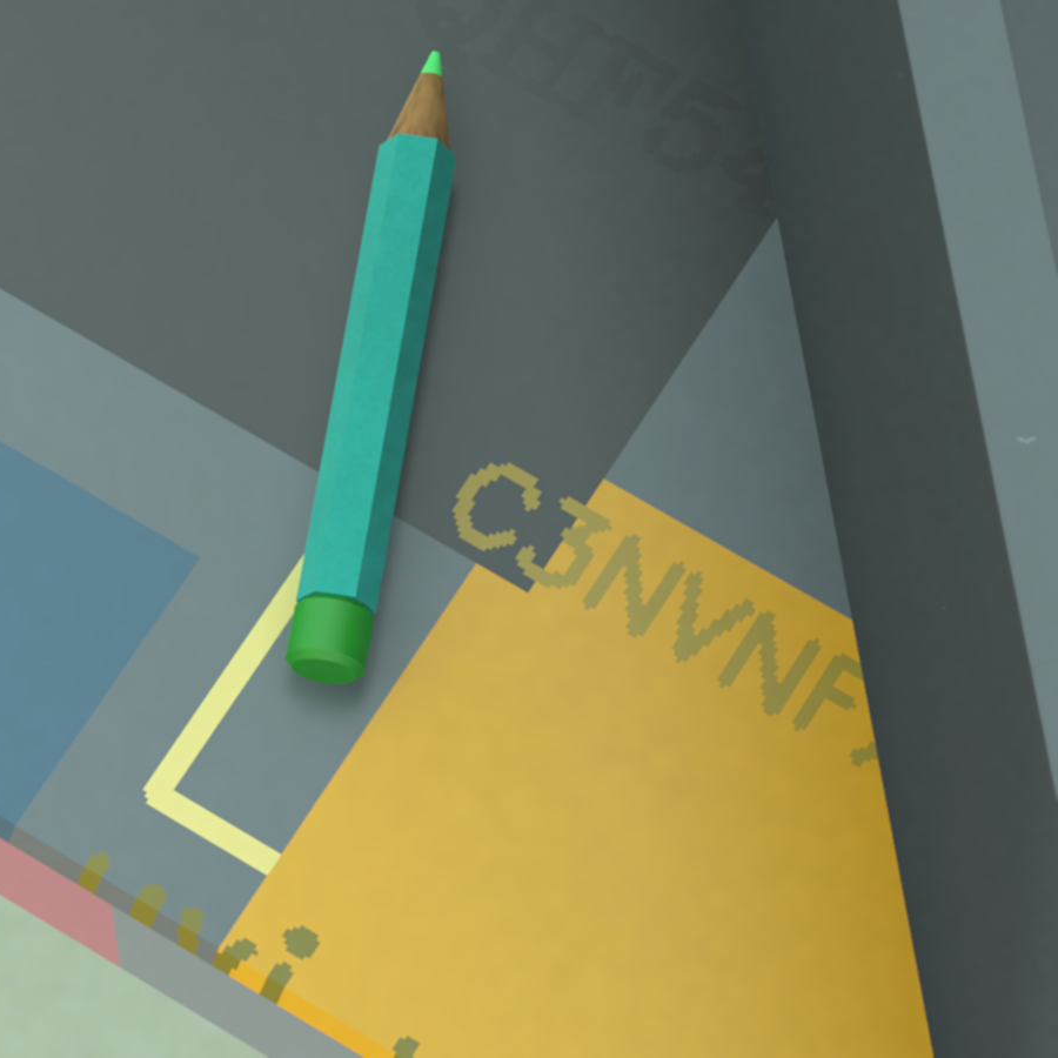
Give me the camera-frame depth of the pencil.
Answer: 699mm
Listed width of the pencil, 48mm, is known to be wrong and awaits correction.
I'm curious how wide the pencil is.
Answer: 10mm
